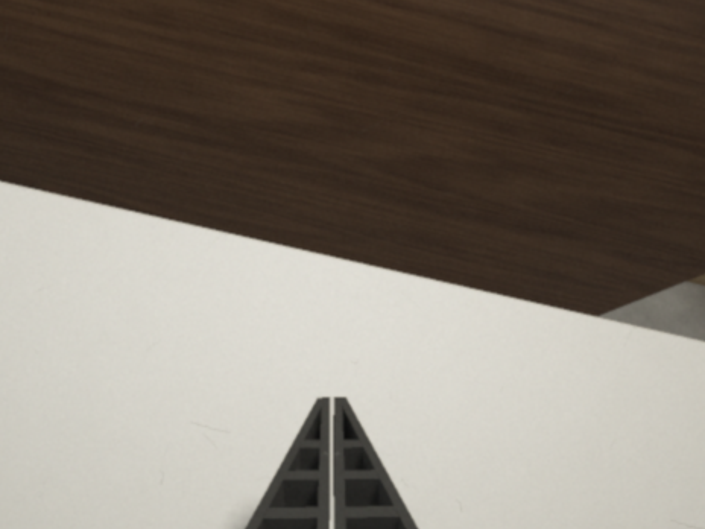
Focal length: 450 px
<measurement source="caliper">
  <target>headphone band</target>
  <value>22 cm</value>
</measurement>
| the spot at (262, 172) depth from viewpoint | 54.1 cm. |
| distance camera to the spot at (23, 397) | 22.7 cm. |
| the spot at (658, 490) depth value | 25.7 cm. |
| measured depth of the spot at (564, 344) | 28.2 cm. |
